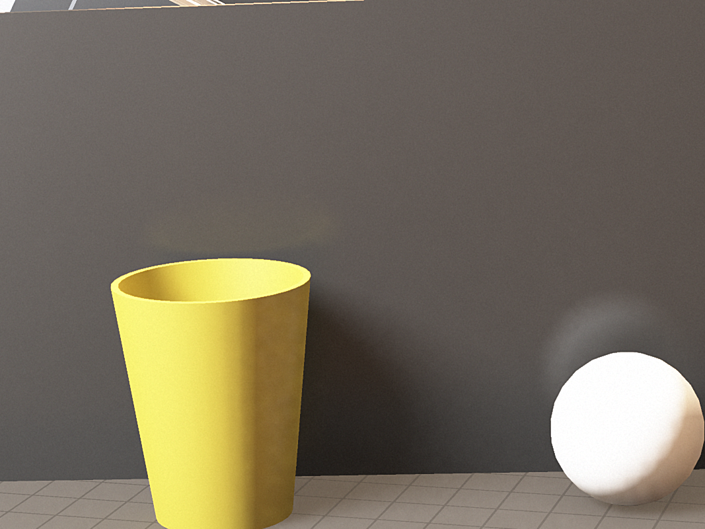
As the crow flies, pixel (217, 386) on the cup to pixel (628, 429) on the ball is 17.4 cm.
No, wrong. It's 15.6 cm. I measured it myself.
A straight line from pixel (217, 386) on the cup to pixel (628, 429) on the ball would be 15.6 cm long.
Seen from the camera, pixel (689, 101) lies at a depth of 85.3 cm.
